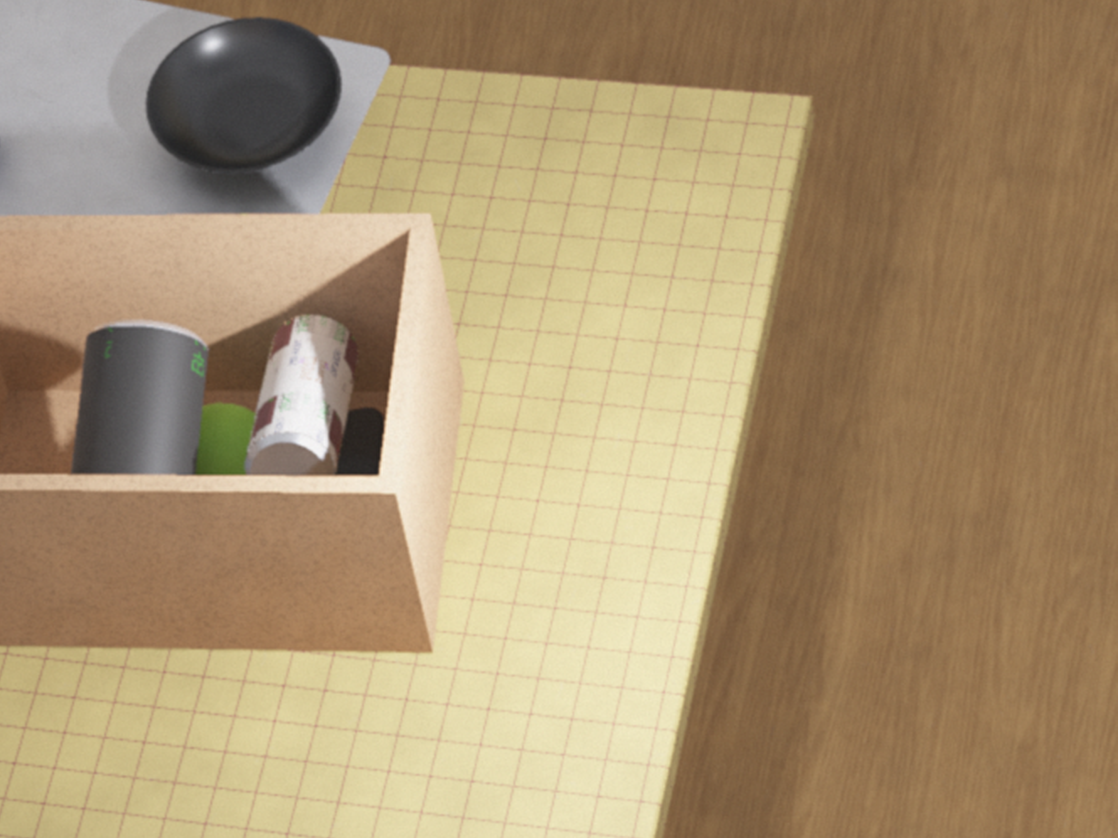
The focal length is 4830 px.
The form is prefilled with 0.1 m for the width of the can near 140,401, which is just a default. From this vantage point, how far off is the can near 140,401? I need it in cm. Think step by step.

True size ≈ 7.2 cm
Edges: (80, 394), (201, 406)
Apparent size = √((201 - 80)² + (406 - 394)²) = 122 px
Distance from the camera = focal length · true size / apparent size = 4830 · 7.2 / 122 = 285.0 cm
